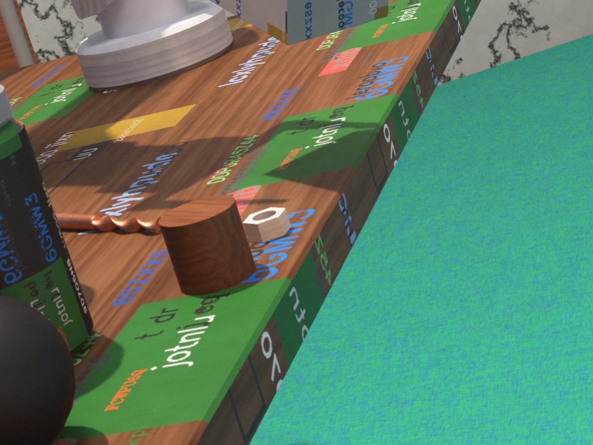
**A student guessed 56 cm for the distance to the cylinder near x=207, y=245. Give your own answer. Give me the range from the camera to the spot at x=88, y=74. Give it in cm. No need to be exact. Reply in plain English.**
In camera coordinates, the spot at x=88, y=74 has a depth of 126 cm.

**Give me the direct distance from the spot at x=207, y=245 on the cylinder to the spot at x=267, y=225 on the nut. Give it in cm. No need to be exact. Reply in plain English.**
The direct distance between the spot at x=207, y=245 on the cylinder and the spot at x=267, y=225 on the nut works out to 6 cm.

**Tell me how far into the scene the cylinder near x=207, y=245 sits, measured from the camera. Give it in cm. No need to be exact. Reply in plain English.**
Seen from the camera, the cylinder near x=207, y=245 lies at a depth of 73 cm.

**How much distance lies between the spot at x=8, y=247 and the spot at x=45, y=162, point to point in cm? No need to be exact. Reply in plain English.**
Taking depth into account, the spot at x=8, y=247 and the spot at x=45, y=162 are 41 cm apart.

